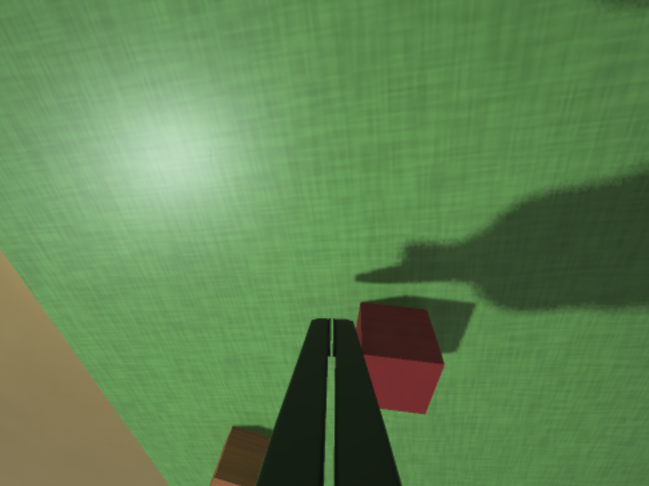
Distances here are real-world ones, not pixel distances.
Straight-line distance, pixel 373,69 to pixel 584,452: 262 mm.
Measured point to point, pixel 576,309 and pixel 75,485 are 430 mm apart.
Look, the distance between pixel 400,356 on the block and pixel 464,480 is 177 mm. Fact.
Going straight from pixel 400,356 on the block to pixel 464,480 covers 177 mm.
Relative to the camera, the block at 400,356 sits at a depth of 121 mm.
